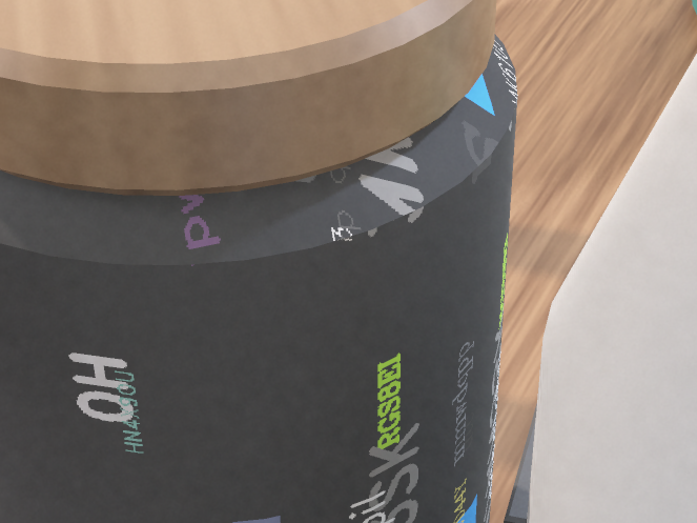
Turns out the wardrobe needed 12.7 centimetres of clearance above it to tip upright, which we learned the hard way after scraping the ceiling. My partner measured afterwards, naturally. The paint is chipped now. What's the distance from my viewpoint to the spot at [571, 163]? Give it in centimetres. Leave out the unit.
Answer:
41
